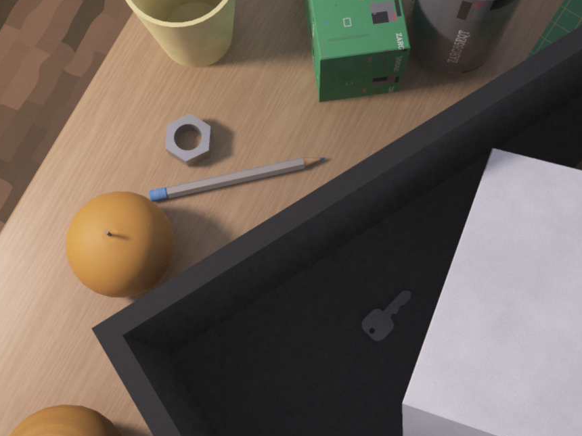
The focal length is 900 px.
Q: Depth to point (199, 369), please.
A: 64.2 centimeters
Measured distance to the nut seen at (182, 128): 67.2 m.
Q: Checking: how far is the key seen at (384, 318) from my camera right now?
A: 64.3 centimeters
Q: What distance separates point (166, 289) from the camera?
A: 48.6 centimeters
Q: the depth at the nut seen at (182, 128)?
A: It looks closer to 67.2 centimeters, so I'd double-check that 67.2 m.
